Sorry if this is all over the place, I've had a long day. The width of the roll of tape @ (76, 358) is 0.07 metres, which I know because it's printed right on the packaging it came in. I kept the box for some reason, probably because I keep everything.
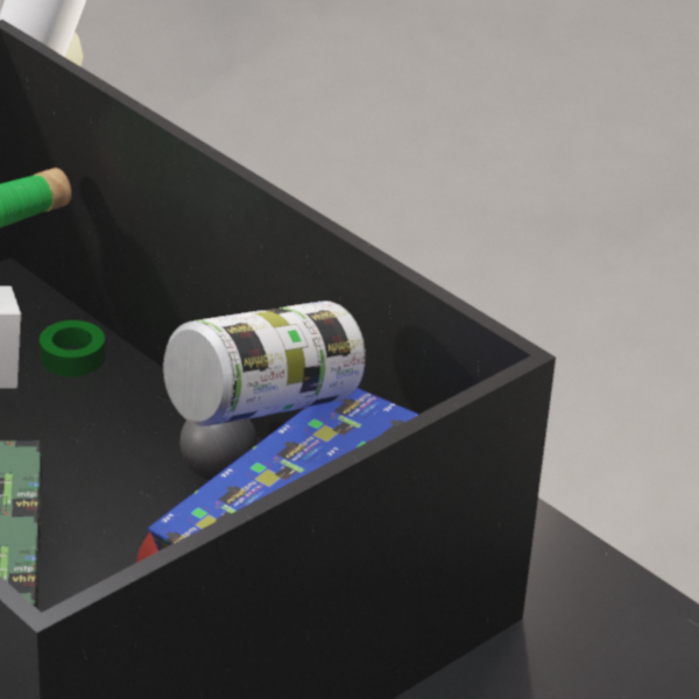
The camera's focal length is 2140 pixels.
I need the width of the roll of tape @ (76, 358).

0.07 metres wide.

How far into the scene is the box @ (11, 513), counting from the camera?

Depth: 2.06 metres.

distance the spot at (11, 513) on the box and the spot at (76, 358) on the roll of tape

0.31 metres

